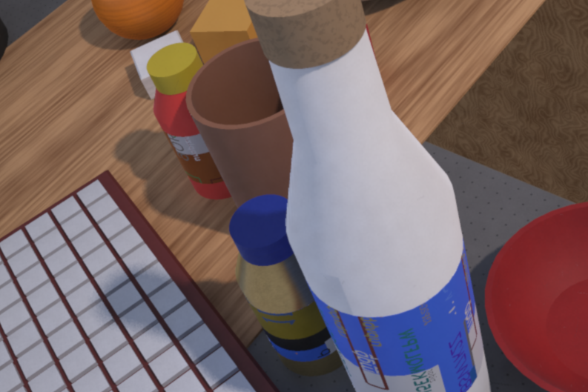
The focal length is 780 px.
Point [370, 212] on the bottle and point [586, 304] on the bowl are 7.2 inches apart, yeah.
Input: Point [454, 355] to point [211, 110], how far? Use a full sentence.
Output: Measured in 3D, the distance from point [454, 355] to point [211, 110] is 8 inches.
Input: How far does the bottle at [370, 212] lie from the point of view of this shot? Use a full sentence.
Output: Relative to the camera, the bottle at [370, 212] sits at a depth of 9.5 inches.
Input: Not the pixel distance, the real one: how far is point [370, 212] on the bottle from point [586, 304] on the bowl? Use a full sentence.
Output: Measured in 3D, the distance from point [370, 212] on the bottle to point [586, 304] on the bowl is 7.2 inches.
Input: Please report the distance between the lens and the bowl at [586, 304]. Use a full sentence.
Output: The bowl at [586, 304] is at a depth of 14.7 inches.
